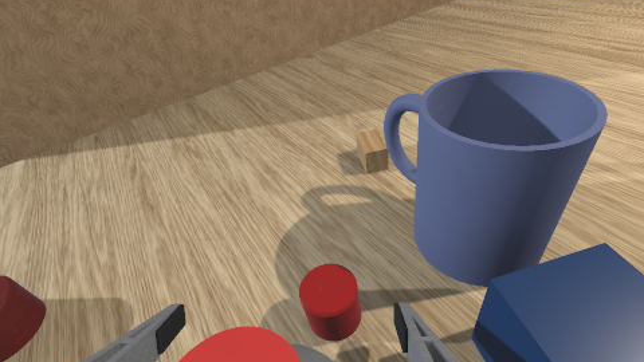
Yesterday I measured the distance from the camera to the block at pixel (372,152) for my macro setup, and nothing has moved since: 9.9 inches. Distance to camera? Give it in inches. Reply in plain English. Depth: 9.9 inches.
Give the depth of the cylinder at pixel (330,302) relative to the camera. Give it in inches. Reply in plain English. 6 inches.
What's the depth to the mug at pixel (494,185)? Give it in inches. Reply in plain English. 5.1 inches from the camera.
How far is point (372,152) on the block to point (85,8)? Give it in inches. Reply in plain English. Straight line: 16.8 inches.
